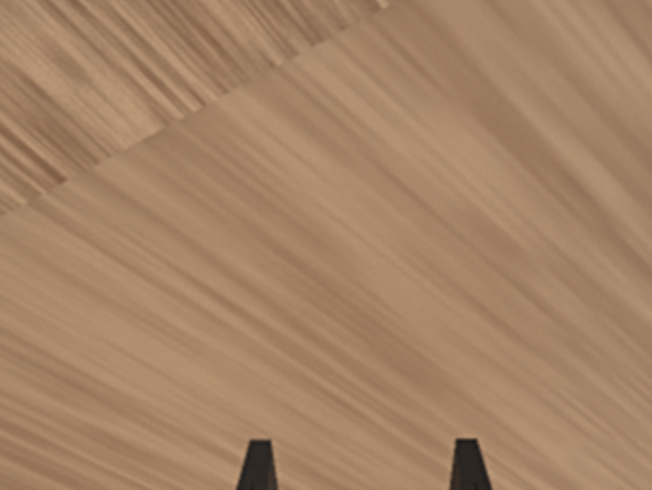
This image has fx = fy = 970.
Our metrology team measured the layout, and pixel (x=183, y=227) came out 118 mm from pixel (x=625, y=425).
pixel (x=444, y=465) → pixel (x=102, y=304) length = 98 mm
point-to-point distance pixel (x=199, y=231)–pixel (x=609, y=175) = 75 mm
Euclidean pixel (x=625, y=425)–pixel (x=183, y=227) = 118 mm
